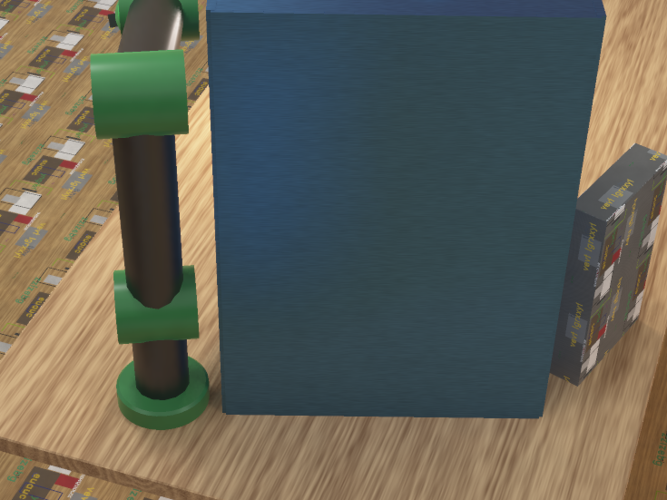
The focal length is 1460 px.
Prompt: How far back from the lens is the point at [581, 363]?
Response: around 2.06m

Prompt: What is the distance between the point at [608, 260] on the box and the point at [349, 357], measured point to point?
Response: around 0.37m

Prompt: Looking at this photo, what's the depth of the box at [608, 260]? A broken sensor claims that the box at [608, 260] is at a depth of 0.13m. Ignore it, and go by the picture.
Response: around 1.97m

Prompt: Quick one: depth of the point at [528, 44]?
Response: around 1.66m

